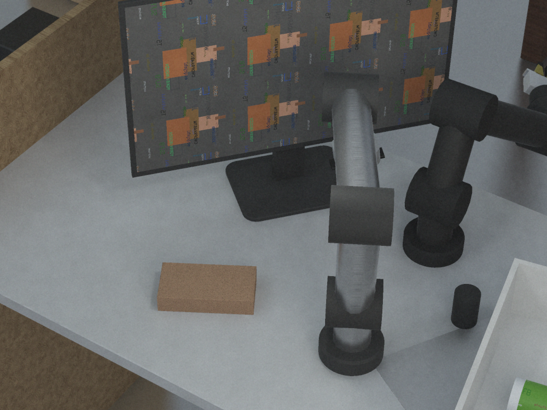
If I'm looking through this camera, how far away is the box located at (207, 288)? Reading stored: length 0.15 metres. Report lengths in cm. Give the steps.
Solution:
Real size = 15.0 cm (your figure)
Opposite edges: (159, 286), (255, 290)
Size in pixels = sqrt((255 - 159)^2 + (290 - 286)^2) = 96 px
Focal length: about 1390 px
Depth = focal length * real size / size in pixels = 1390 * 15.0 / 96 = 217.2 cm
